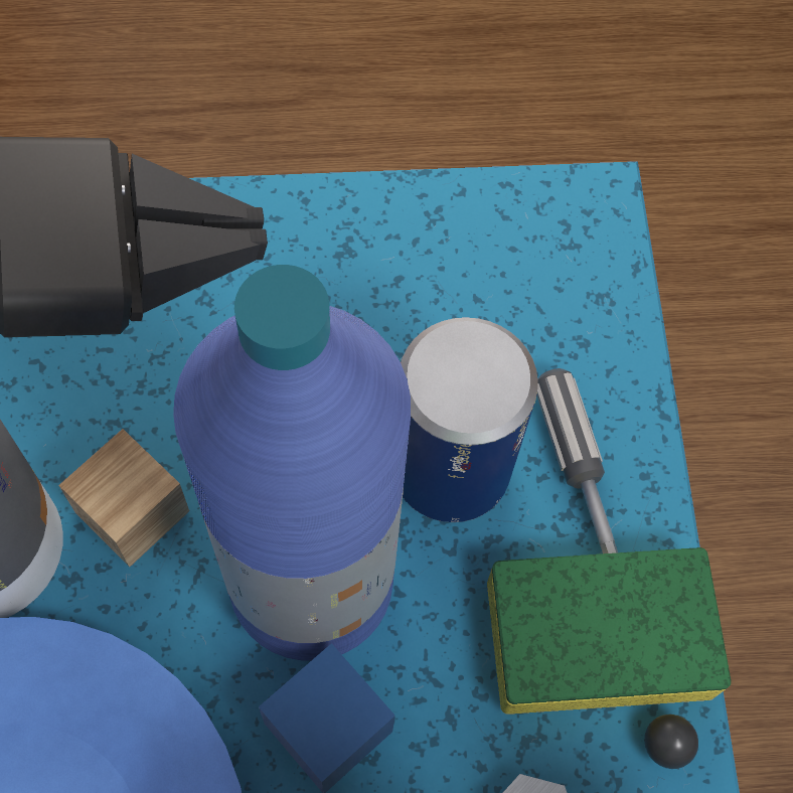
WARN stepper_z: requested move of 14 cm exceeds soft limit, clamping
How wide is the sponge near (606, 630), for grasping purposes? That'd be about 7.6 cm.
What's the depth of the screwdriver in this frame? It's 69.9 cm away.
